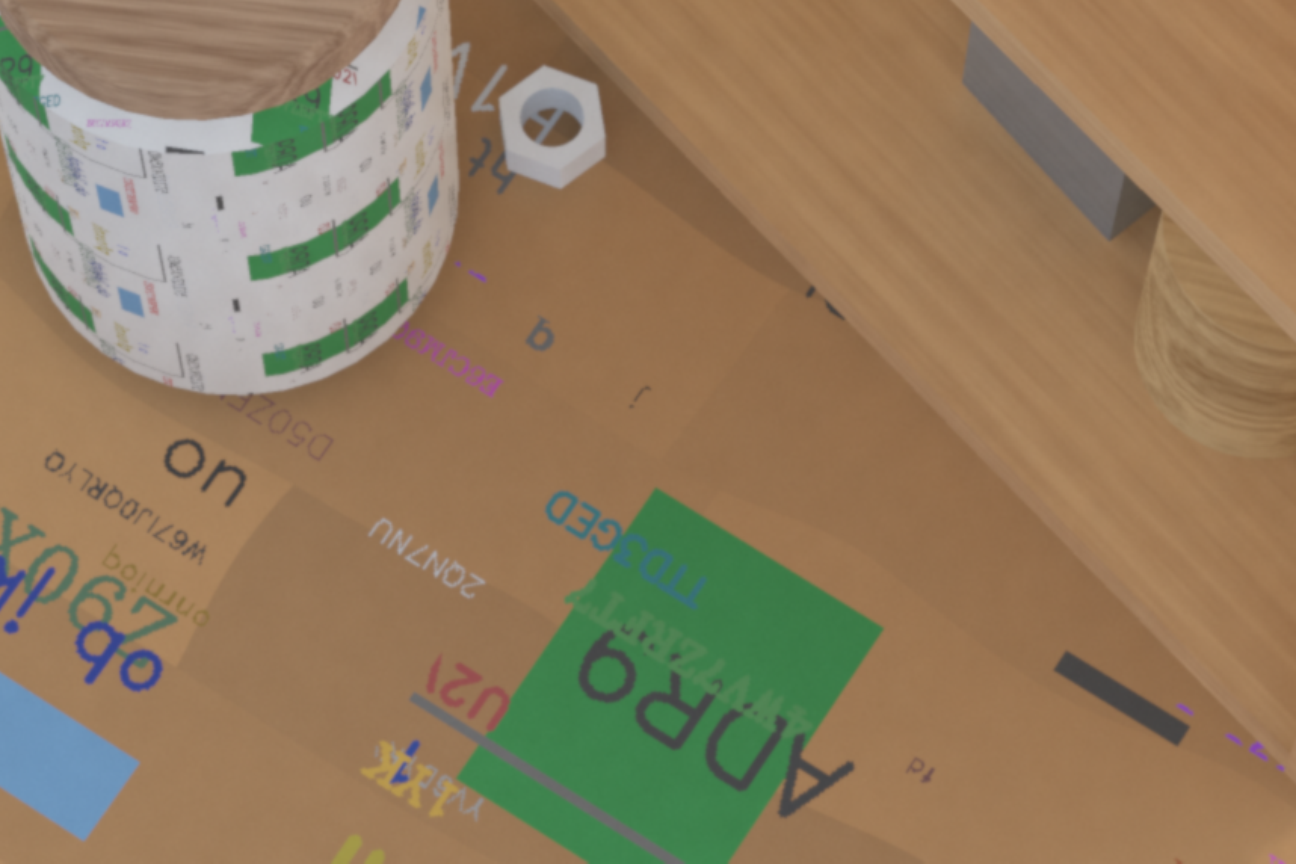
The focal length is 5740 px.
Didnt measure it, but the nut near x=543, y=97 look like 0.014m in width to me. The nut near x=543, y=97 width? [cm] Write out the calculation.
Distance ≈ 111.6 cm
Edges: (504, 135), (602, 119)
Apparent span = √((602 − 504)² + (135 − 119)²) = 99 px
True span = distance × apparent span / focal length = 111.6 × 99 / 5740 = 1.9 cm
